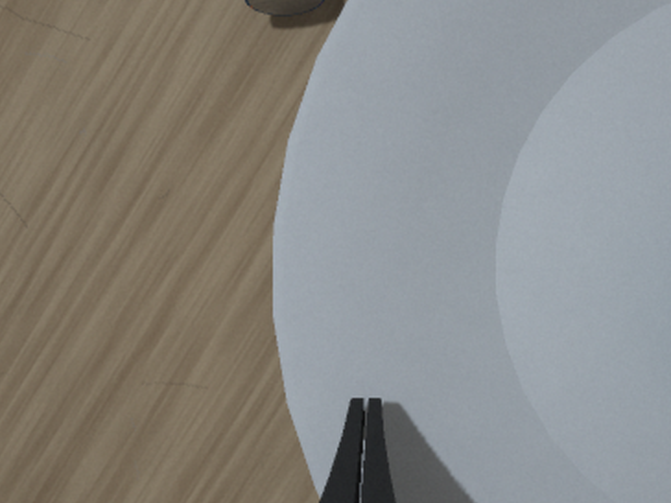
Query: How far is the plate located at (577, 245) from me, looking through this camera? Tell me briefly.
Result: Close to 0.181 m.
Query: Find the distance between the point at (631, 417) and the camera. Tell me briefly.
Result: Roughly 0.173 m from the viewpoint.
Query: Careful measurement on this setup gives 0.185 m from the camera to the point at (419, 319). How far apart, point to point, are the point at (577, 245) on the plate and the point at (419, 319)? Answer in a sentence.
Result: I get 0.042 m.
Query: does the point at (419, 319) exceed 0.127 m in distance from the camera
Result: Yes
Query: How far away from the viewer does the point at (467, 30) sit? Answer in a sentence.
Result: The depth is 0.185 m.
